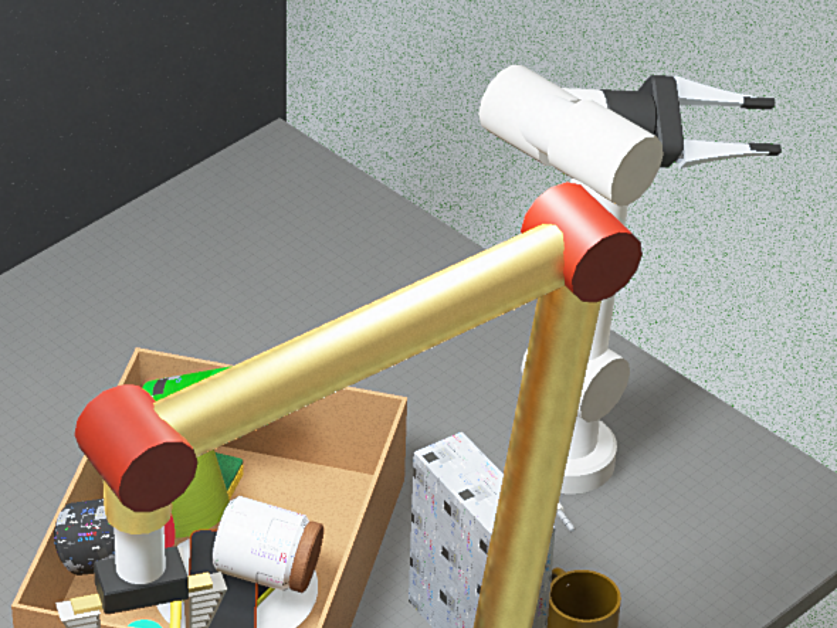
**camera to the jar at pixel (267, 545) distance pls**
9.7 feet

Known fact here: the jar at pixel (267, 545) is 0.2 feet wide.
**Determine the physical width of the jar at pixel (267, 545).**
0.2 feet

